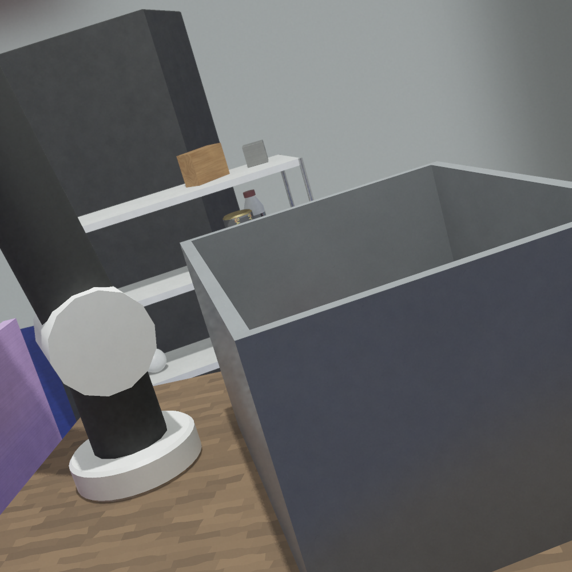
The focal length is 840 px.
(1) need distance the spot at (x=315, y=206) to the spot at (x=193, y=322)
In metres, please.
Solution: Around 2.039 meters, point to point.
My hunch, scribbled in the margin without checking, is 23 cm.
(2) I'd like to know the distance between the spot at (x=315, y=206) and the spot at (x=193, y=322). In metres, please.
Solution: ~2.039 meters
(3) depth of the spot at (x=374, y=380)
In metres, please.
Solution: Roughly 0.54 meters.
